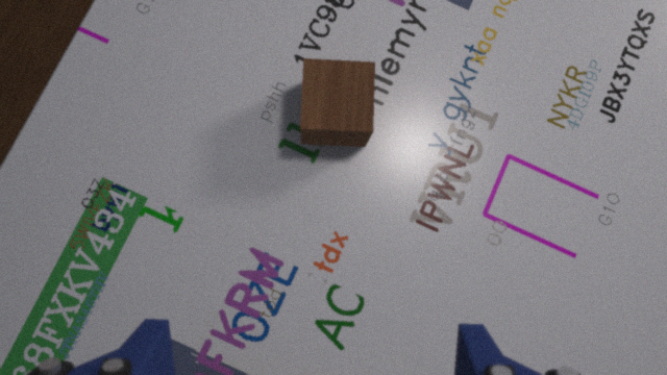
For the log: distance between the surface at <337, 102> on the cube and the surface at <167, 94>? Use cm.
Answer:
10.5 cm
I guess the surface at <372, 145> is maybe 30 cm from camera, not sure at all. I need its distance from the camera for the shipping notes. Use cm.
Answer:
32 cm
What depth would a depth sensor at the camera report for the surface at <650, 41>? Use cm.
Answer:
33.8 cm
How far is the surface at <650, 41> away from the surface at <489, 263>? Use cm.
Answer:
17.4 cm
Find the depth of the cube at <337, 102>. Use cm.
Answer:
28.3 cm
